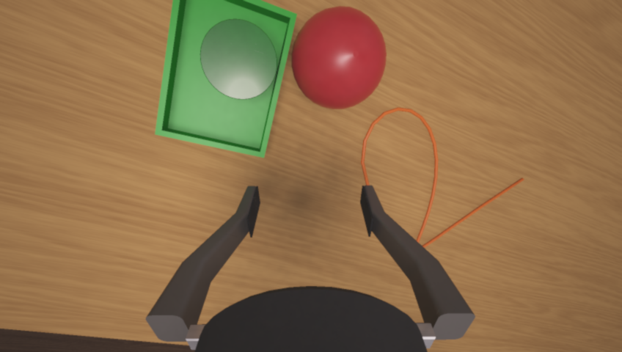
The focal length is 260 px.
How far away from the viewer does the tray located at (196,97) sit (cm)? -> 20.2 cm.
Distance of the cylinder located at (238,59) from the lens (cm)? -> 17.3 cm.
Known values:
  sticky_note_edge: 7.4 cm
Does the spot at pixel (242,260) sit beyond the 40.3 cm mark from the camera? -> No.
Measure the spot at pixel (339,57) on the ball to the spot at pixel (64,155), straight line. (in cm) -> 21.1 cm.
